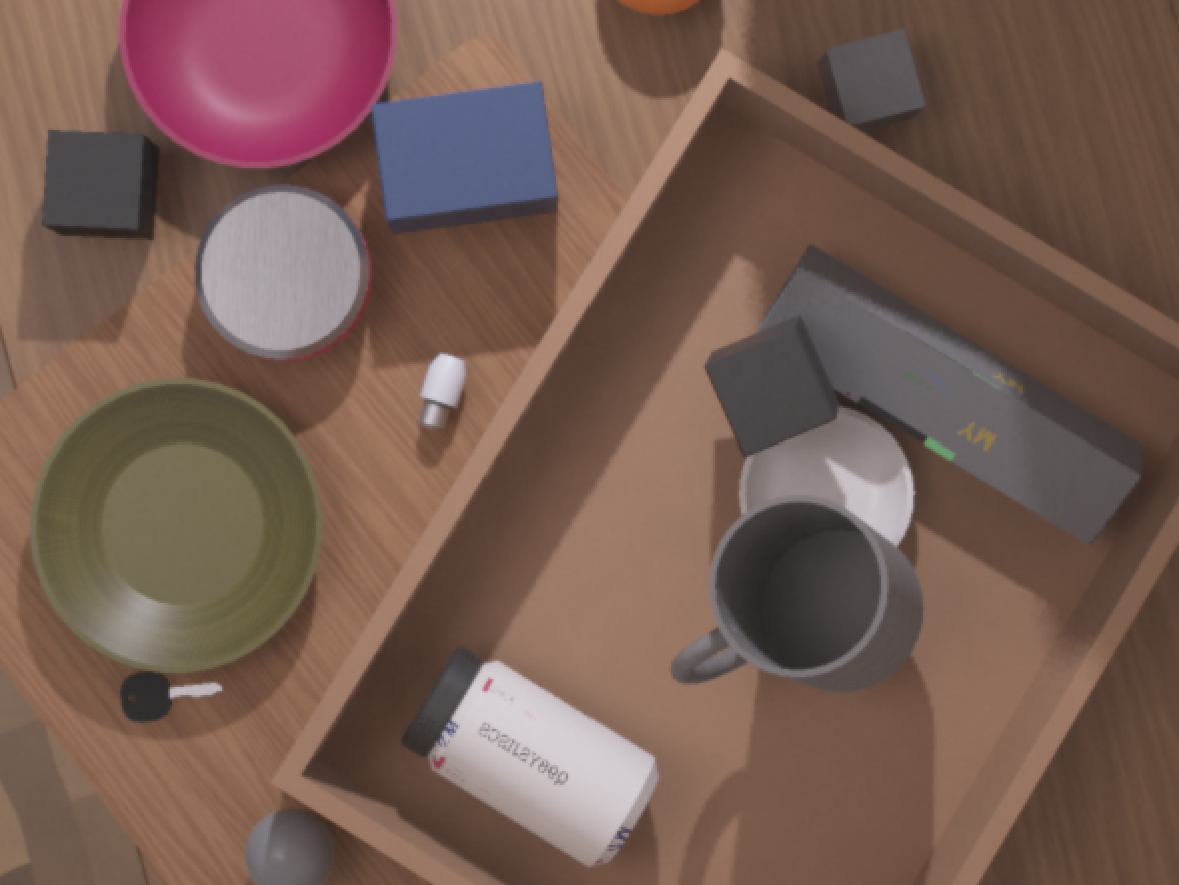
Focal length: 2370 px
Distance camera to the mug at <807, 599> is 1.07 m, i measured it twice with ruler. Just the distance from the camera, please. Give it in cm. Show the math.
Distance from the camera = 107.0 cm, as given
Answer: 107.0 cm
